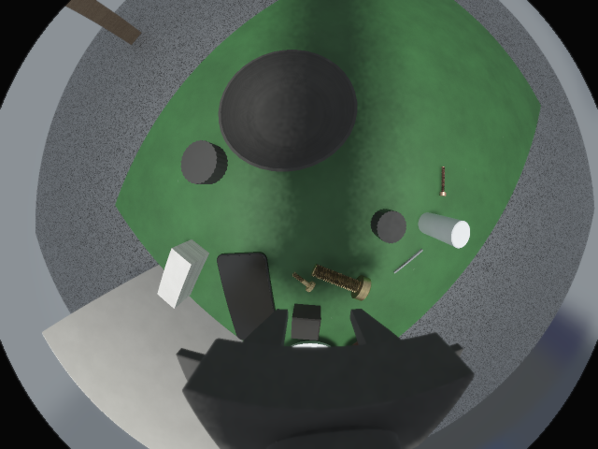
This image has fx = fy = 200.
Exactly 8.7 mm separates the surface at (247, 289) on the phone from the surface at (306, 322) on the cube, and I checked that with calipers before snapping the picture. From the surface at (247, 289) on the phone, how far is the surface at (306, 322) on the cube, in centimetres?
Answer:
About 8.7 centimetres, going by the photo. Is 8.7 mm a typo?
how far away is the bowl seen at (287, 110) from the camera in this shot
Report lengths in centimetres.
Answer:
Estimated at 20.8 centimetres.
